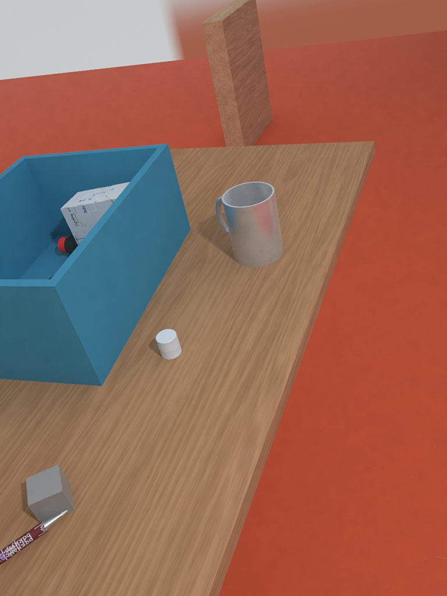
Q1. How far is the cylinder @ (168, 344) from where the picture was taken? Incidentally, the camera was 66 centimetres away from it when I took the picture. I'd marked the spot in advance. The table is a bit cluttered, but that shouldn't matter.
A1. 66 centimetres

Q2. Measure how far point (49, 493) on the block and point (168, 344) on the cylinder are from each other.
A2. about 21.9 centimetres

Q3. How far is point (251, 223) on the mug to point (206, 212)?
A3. about 22.6 centimetres

